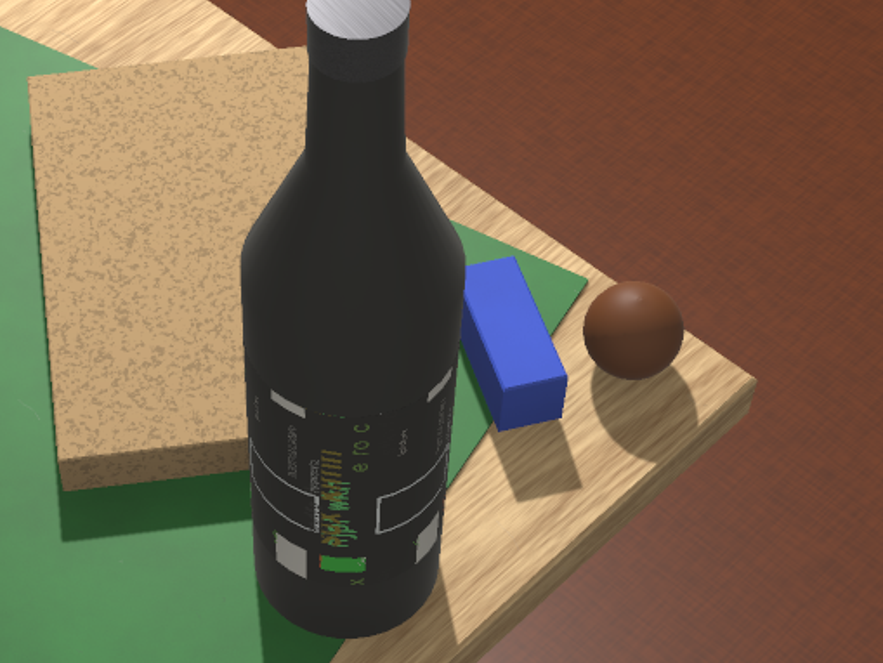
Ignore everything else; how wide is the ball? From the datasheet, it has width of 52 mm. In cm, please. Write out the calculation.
Physical size = 5.2 cm (your figure)
Answer: 5.2 cm
